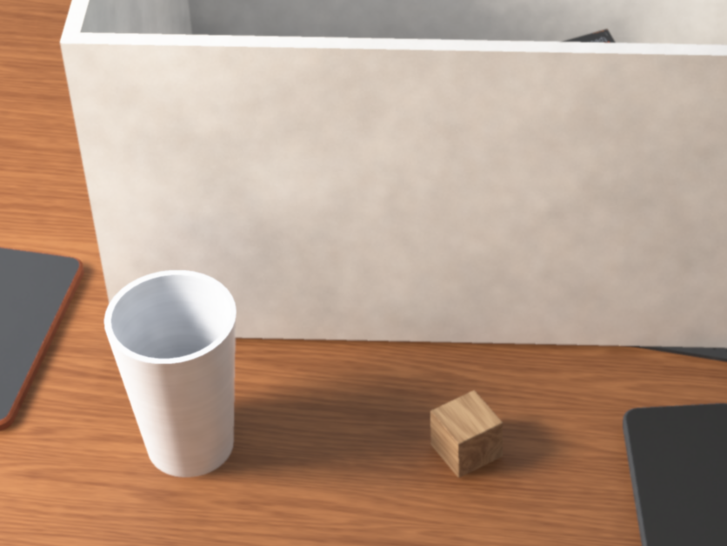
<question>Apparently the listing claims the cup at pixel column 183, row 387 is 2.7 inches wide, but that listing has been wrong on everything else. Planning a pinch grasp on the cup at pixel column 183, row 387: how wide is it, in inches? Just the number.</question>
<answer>2.4</answer>
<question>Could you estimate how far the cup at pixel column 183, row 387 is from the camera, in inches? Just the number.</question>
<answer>41.3</answer>
